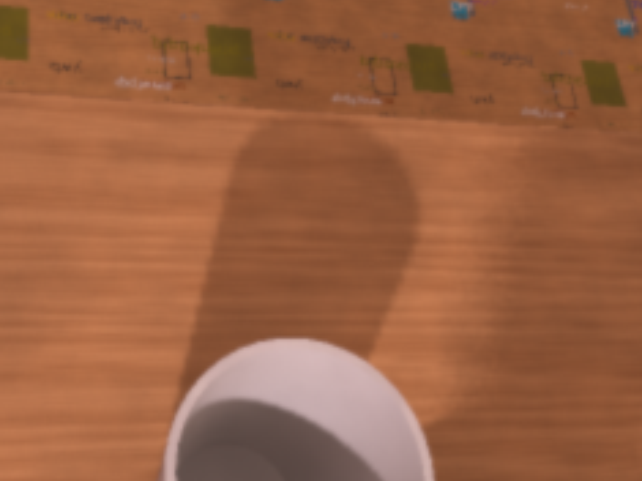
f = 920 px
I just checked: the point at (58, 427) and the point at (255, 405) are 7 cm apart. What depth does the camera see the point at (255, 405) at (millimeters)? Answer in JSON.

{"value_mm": 285}

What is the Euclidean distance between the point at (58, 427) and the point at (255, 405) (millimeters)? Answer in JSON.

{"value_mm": 70}

